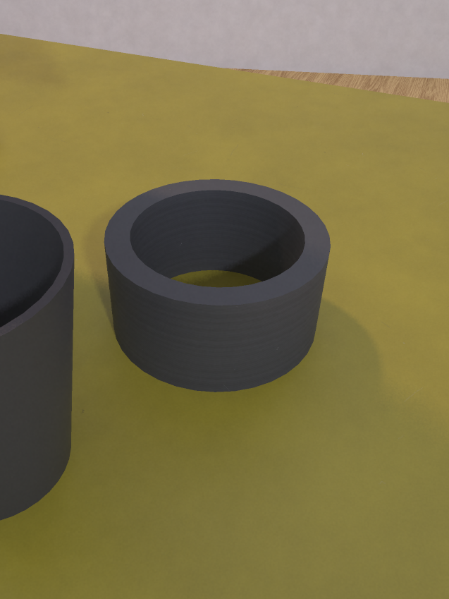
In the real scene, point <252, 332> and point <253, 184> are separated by 0.092 meters, point to point.
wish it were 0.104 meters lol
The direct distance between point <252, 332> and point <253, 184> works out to 0.092 meters.
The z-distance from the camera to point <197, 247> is 0.312 meters.
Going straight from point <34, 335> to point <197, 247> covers 0.161 meters.
